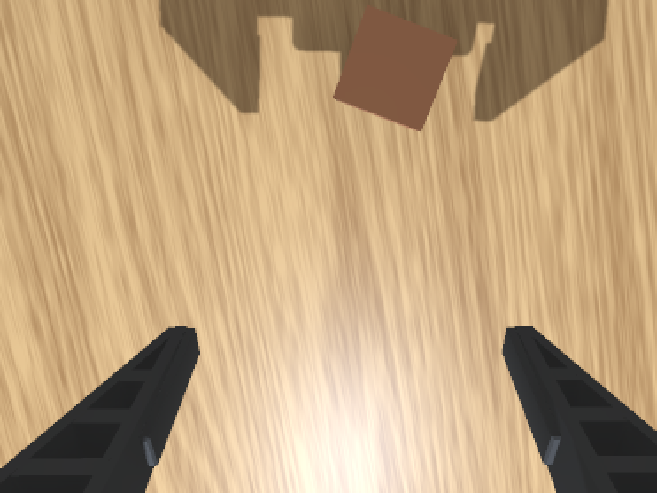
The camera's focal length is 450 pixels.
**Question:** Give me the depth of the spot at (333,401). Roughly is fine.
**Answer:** 22cm

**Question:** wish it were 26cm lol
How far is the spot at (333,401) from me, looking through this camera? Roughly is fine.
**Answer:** 22cm

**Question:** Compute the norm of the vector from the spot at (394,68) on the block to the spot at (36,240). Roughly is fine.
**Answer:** 17cm

